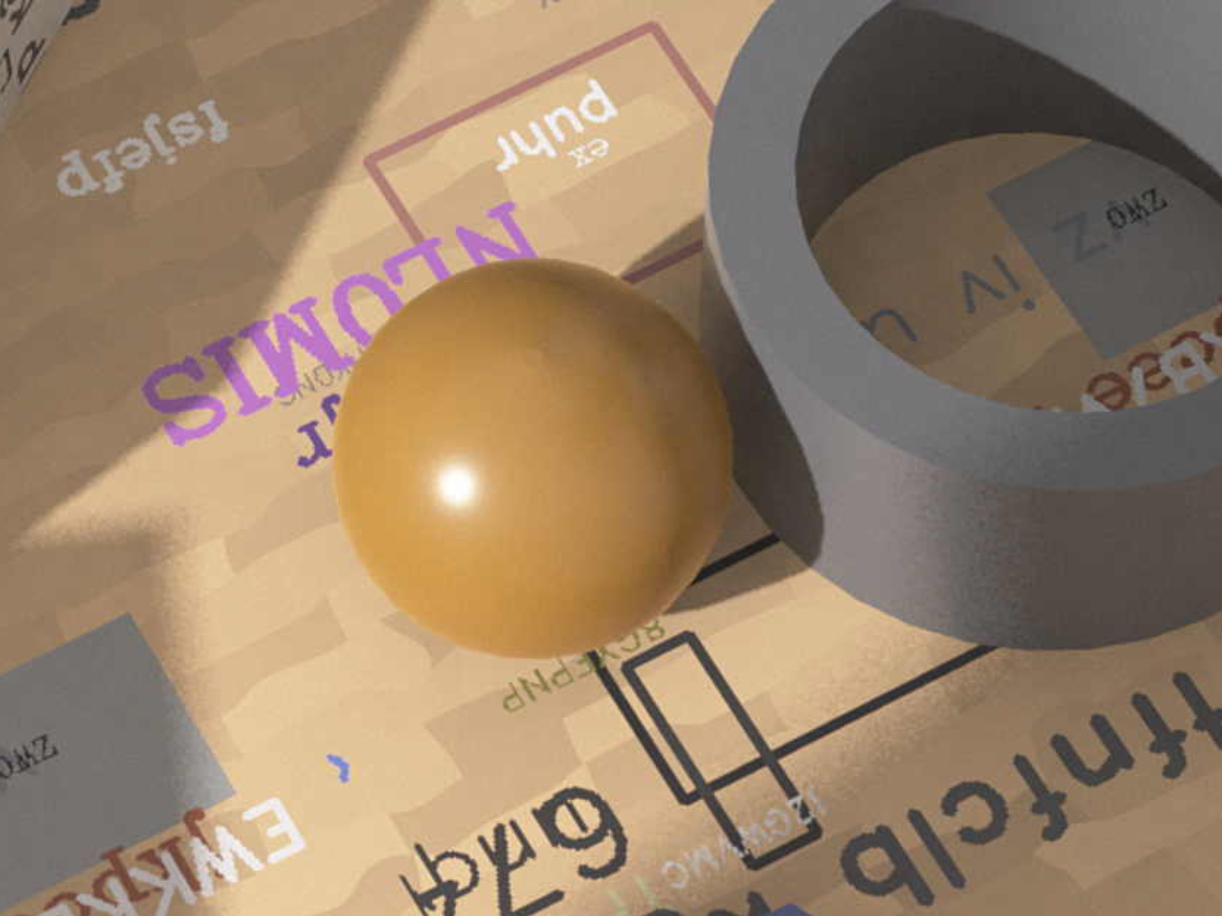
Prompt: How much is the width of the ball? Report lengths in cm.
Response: Close to 5.5 centimetres.

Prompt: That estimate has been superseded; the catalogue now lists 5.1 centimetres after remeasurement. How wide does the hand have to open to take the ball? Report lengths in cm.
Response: 5.1 centimetres, going by the figure you gave.

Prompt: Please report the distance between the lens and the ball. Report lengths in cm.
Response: 68.9 centimetres from the camera.

